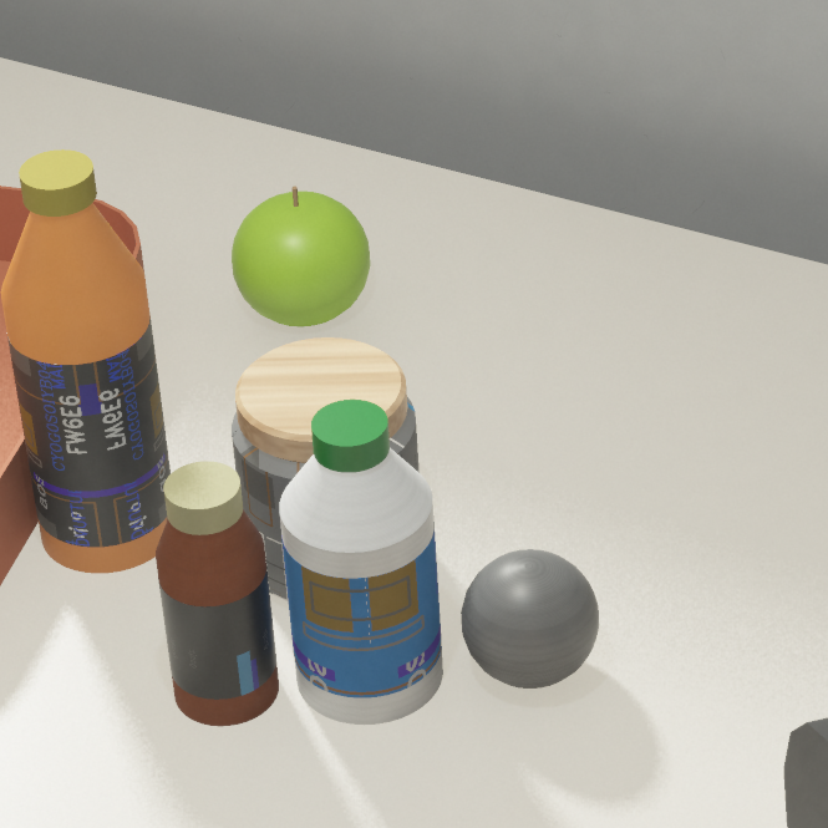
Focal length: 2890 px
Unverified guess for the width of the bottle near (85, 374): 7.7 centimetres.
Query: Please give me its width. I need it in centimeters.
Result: 5.8
